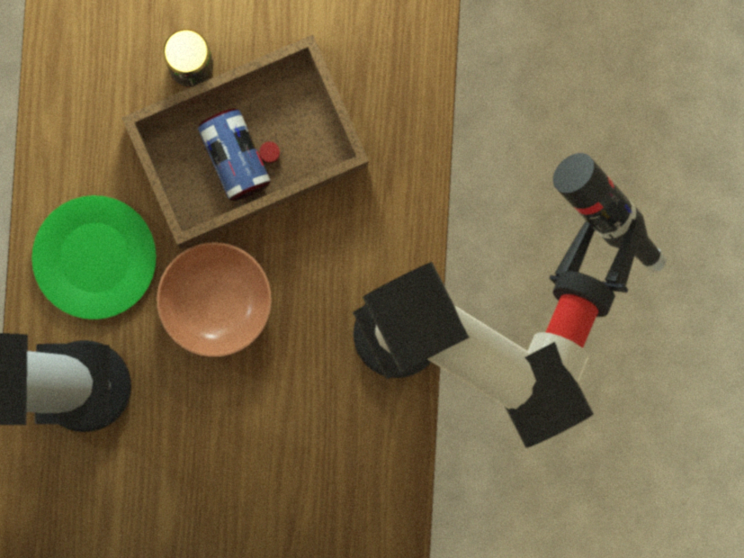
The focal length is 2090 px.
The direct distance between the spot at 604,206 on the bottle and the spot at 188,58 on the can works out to 0.65 m.
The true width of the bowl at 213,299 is 0.16 m.
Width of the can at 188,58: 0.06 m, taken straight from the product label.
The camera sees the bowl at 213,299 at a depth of 2.88 m.
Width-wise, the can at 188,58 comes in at 0.06 m.
